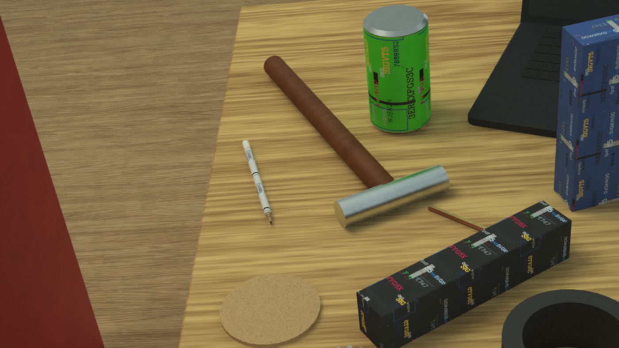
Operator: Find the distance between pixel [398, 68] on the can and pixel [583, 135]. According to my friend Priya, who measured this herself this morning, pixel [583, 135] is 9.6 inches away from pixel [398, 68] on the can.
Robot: 9.6 inches
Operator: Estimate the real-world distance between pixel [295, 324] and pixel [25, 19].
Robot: 104.5 inches
